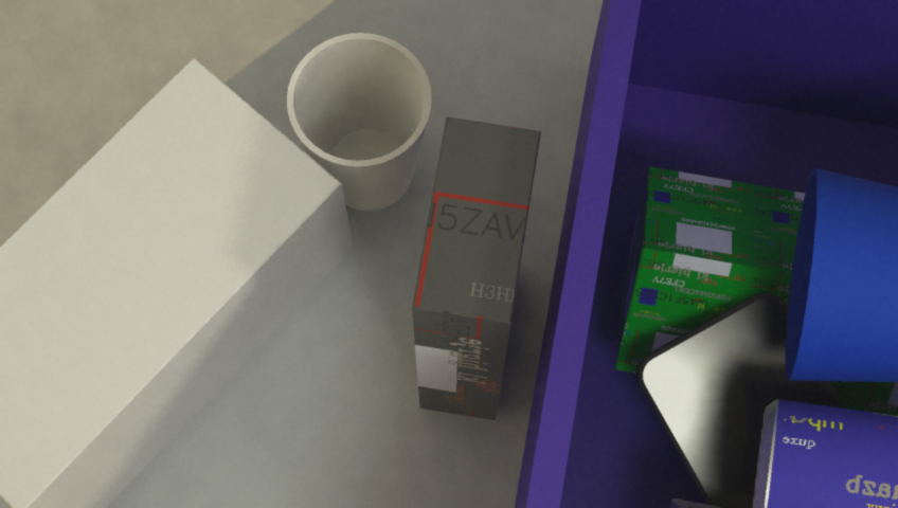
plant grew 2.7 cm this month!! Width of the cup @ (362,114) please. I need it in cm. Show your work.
Distance ≈ 72.2 cm
Opposite edges: (310, 157), (425, 73)
Apparent size = sqrt((425 - 310)^2 + (157 - 73)^2) = 142 px
Focal length ≈ 1540 px
Actual size = distance * apparent size / focal length = 72.2 * 142 / 1540 = 6.7 cm
